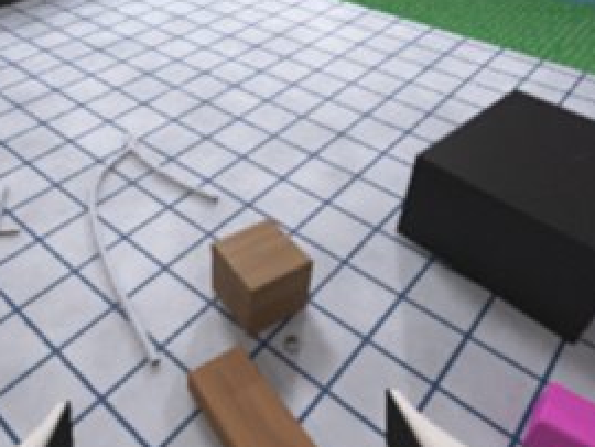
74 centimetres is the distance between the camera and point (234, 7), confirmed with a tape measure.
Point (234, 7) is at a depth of 74 centimetres.
